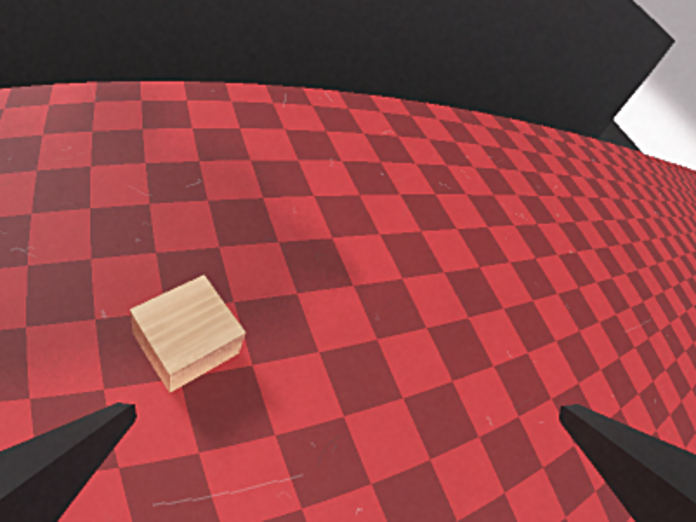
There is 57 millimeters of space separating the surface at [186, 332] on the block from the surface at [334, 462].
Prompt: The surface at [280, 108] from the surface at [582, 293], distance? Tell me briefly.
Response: It comes to 193 millimeters.

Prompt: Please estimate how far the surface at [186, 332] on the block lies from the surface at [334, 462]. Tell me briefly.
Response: Straight line: 57 millimeters.

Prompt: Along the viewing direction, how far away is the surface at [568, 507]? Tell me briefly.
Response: 135 millimeters from the camera.

